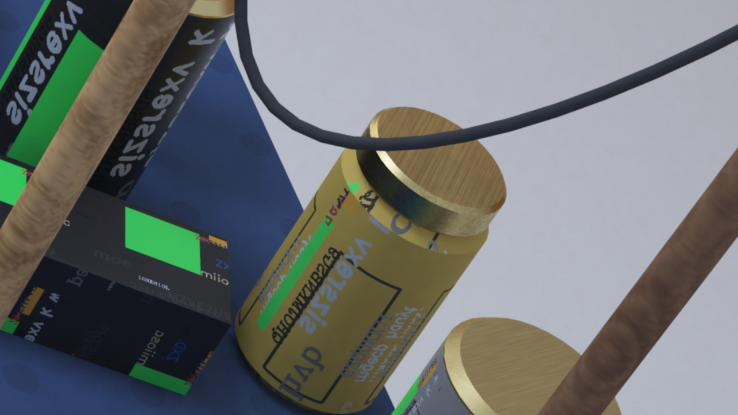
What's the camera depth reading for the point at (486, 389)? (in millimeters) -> 1010
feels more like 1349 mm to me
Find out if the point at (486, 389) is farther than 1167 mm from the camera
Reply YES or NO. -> NO
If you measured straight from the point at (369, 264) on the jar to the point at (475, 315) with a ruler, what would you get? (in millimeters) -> 1345
